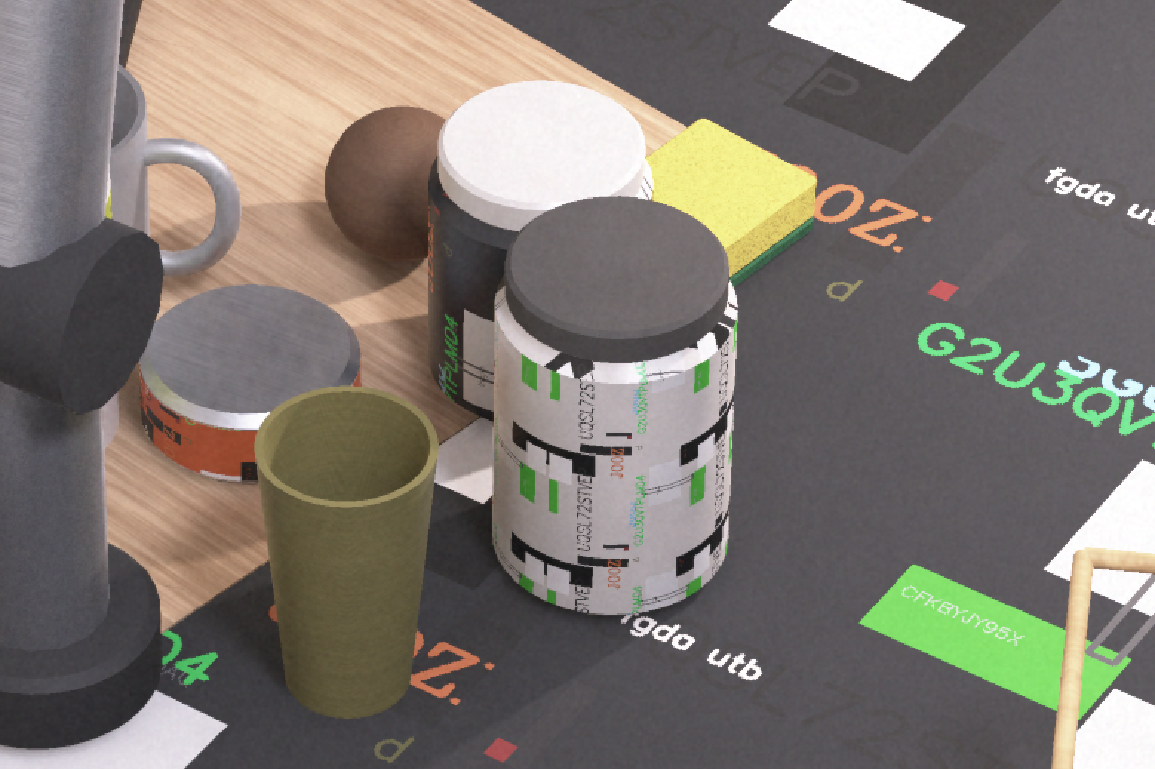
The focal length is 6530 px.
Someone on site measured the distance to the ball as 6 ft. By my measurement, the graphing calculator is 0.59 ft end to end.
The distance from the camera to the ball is 6 ft.
